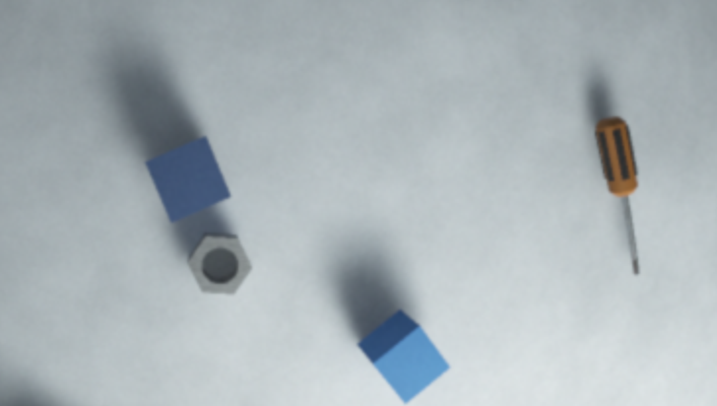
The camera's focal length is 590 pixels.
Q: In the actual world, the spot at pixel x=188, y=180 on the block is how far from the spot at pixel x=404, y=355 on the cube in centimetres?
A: The distance is about 12.7 cm.
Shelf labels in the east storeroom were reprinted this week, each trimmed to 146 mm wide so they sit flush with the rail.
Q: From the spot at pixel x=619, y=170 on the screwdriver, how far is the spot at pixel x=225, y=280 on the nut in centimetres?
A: Estimated: 21.7 cm.
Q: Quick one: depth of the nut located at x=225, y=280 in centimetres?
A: It's 26.1 cm away.
